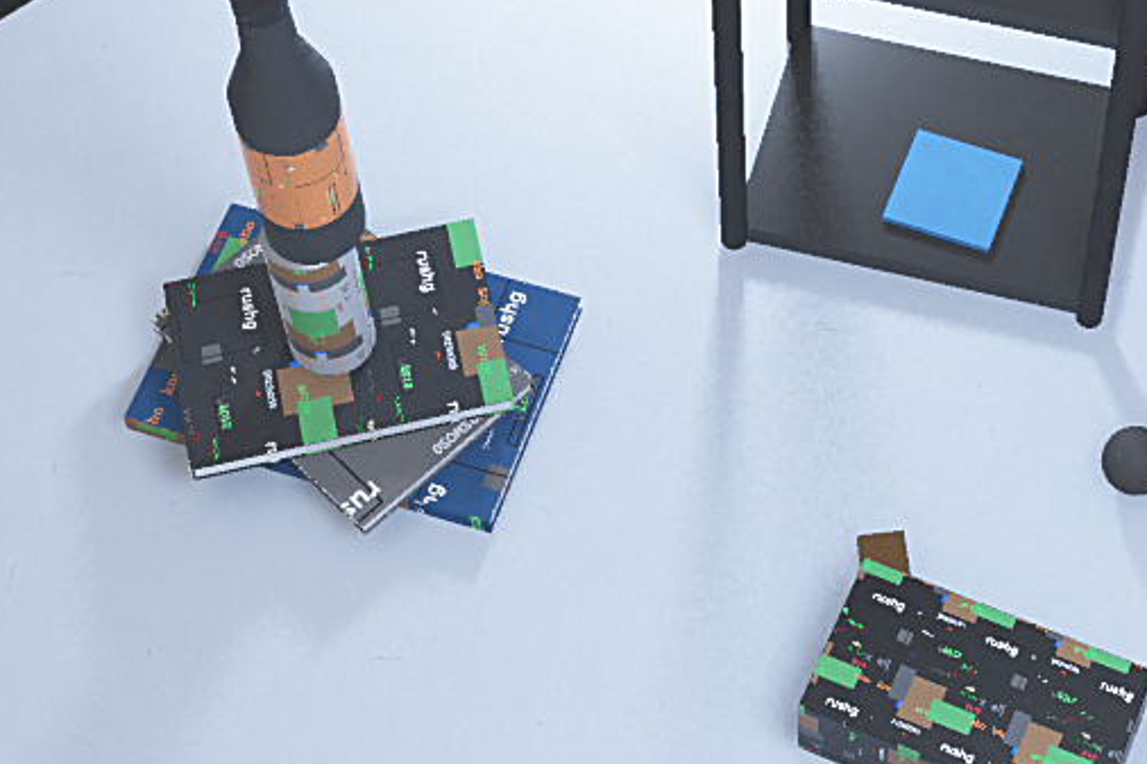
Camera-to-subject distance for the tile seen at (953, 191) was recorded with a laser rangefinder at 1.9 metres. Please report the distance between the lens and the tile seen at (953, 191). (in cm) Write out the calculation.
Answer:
Distance from the camera ~ 190.0 cm (given)
There's nothing to calculate: the depth is 190.0 cm.
